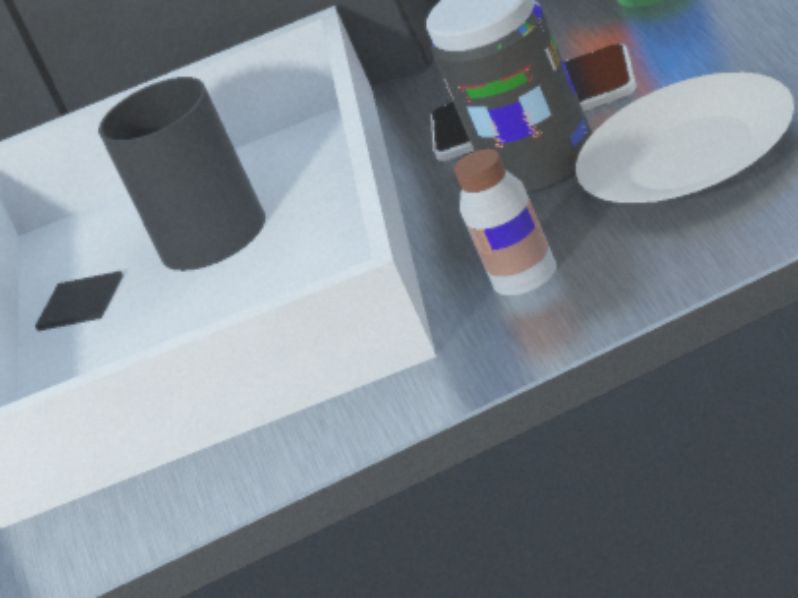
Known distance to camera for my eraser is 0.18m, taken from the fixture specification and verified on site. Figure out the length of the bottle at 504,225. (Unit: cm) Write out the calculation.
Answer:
Depth ≈ 192.5 cm
Edge pixels: (472, 152), (531, 290)
Size in the image = √((531 − 472)² + (290 − 152)²) = 150 px
Focal length ≈ 3030 px
Physical size = depth × size in the image / focal length = 192.5 × 150 / 3030 = 9.5 cm
